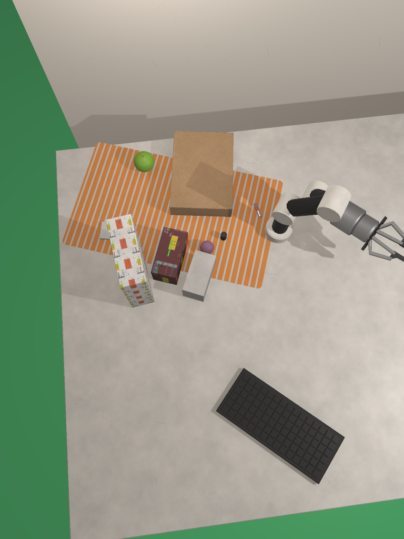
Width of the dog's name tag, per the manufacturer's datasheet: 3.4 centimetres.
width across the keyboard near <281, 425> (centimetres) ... 12.9
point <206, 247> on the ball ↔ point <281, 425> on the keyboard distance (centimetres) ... 50.2
